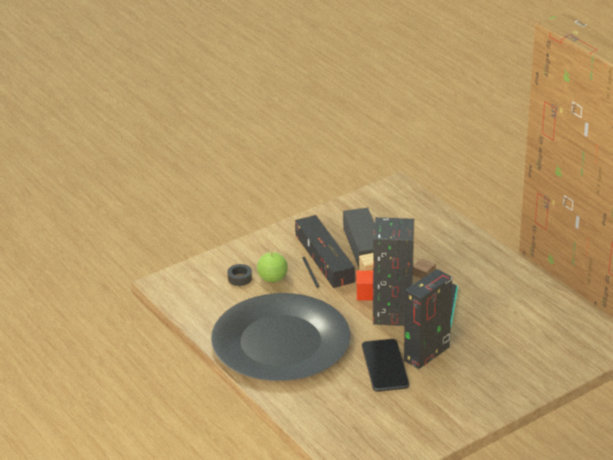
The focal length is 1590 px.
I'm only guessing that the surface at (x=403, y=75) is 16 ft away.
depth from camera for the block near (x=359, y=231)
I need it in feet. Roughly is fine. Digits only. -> 11
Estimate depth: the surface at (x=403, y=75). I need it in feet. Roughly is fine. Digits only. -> 18
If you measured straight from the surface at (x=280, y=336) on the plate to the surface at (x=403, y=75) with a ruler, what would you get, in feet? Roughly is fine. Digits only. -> 9
